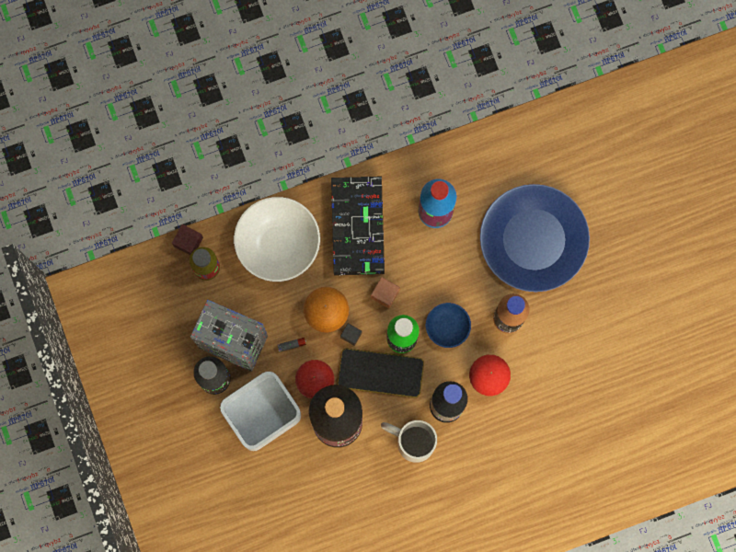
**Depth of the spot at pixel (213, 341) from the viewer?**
2.98 m

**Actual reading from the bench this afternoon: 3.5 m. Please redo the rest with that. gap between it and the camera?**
3.5 m

